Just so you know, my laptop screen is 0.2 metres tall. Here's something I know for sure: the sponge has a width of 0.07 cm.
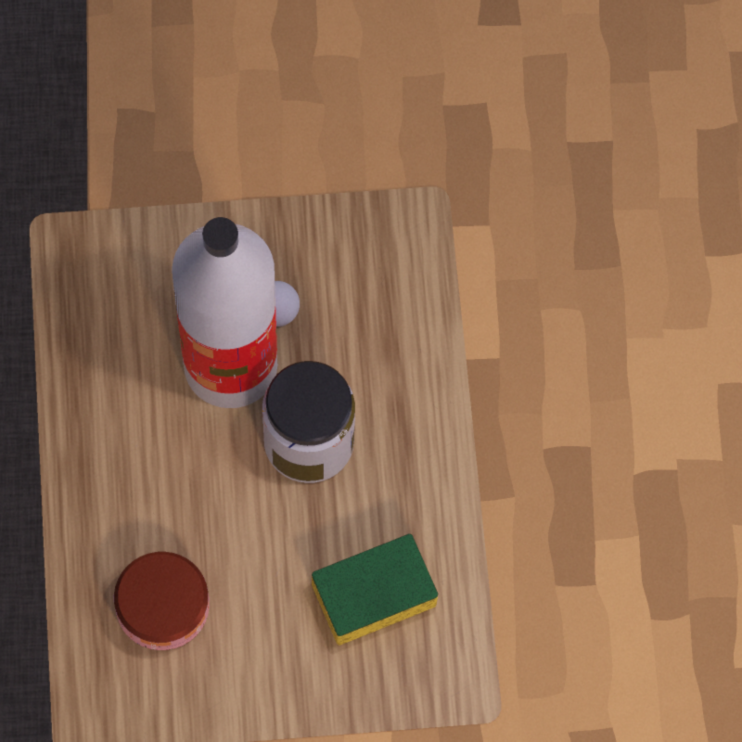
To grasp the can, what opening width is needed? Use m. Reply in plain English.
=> It's about 0.08 metres across.
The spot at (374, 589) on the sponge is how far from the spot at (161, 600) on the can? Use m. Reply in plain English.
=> Around 0.19 metres, point to point.
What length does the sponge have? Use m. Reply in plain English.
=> I make the sponge about 0.1 metres.
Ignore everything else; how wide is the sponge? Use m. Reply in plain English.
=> That 0.07 cm doesn't fit this picture. I'd estimate 0.07 metres.
